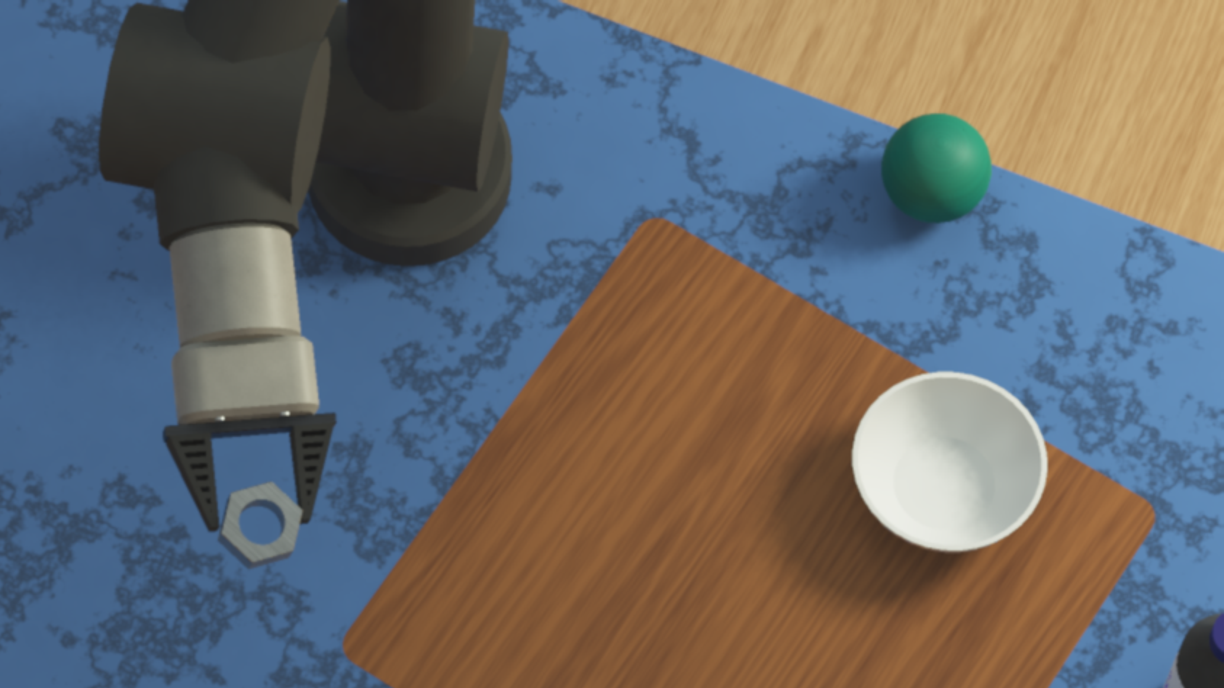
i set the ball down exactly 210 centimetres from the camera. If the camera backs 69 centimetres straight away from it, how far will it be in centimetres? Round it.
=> 279 centimetres
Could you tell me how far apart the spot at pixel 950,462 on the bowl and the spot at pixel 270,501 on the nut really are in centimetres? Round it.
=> 41 centimetres
